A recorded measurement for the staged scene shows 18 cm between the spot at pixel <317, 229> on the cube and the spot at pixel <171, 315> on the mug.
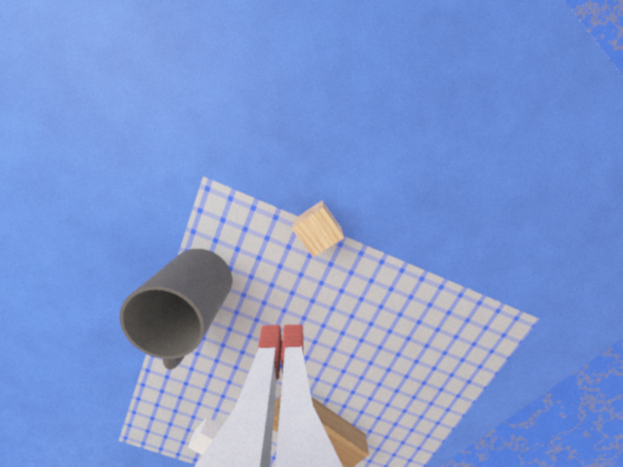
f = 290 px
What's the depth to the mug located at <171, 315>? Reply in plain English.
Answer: 30.7 cm from the camera.
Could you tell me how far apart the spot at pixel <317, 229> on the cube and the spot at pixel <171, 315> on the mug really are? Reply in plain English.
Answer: 18 cm, as you mentioned.
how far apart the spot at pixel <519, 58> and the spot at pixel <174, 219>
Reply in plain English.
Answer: It comes to 36.9 cm.
